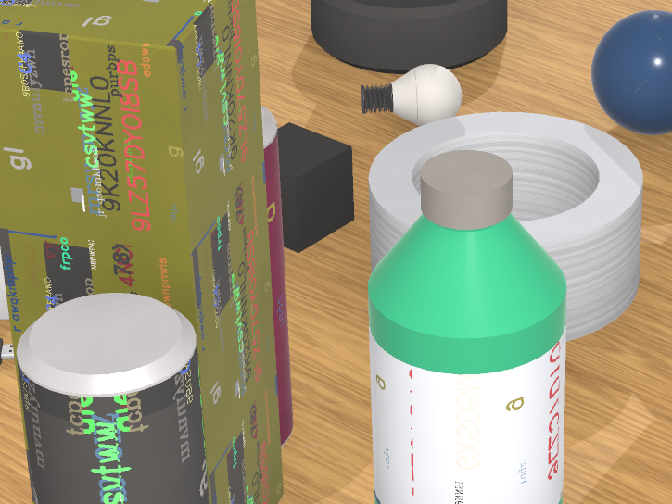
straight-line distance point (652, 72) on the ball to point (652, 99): 1.2 cm
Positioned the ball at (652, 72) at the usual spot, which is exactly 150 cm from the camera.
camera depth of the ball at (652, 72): 150 cm
